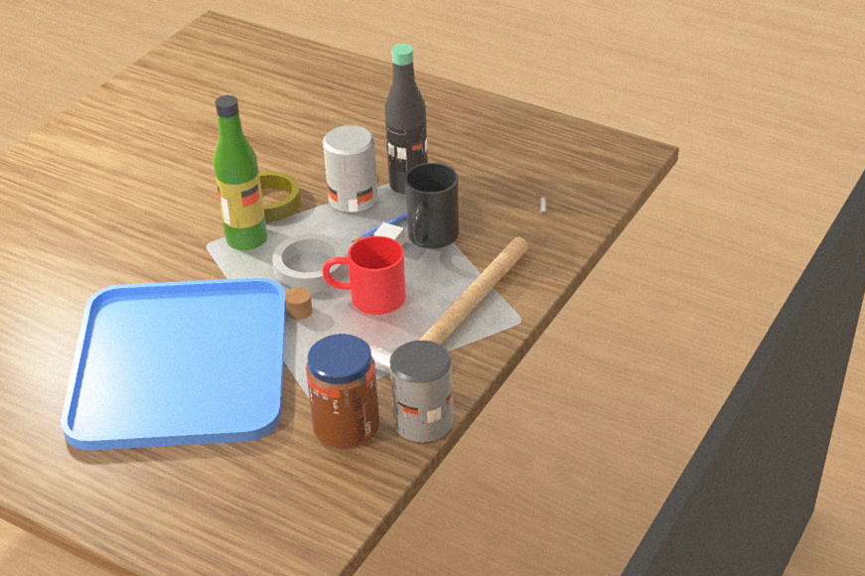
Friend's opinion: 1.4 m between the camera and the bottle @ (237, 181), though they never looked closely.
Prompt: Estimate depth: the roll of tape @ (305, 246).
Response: roughly 1.96 m

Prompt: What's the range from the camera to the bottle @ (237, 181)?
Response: roughly 1.89 m

